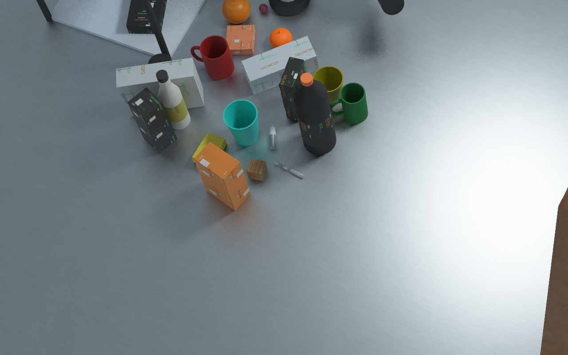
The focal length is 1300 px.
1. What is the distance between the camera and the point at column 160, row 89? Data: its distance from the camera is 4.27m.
4.27m
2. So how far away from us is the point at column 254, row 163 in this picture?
about 4.29m
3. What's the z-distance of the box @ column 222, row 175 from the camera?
about 4.09m
